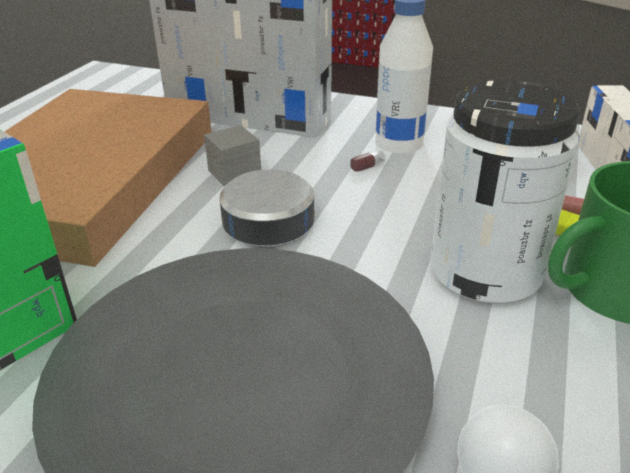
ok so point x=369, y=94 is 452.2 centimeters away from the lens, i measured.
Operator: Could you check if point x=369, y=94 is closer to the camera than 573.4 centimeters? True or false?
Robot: True.
